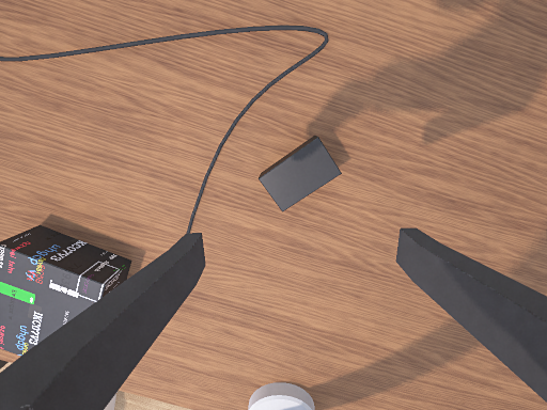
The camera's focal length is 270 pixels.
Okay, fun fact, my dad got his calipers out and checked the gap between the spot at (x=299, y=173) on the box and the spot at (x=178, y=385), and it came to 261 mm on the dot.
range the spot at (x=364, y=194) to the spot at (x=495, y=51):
124 mm.
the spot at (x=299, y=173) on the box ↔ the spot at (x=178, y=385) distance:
261 mm.
